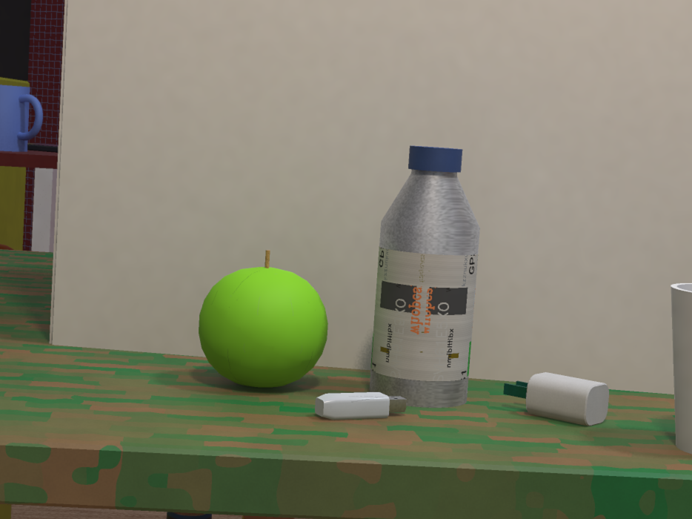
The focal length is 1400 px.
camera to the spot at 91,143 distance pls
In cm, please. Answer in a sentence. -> It's about 89 cm away.
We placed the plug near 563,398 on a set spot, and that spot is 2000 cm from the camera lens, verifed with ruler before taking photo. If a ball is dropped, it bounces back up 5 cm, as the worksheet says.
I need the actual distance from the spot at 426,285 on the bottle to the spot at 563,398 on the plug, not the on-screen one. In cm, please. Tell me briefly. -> Roughly 10 cm in a straight line.
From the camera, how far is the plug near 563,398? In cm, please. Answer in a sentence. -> It looks closer to 76 cm, so I'd double-check that 2000 cm.
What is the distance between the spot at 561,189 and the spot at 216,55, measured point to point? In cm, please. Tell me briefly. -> Estimated: 23 cm.
